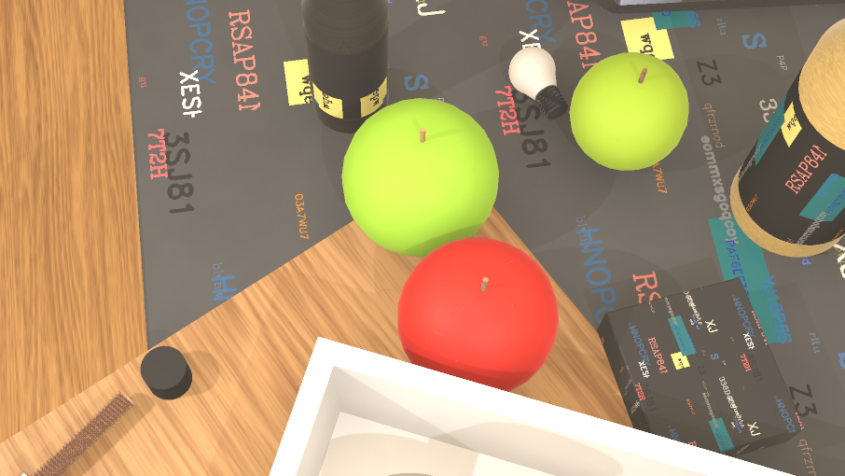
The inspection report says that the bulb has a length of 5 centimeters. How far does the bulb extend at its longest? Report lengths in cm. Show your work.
Actual span ≈ 5.0 cm (your figure)
There's nothing to calculate: the length is 5.0 cm.
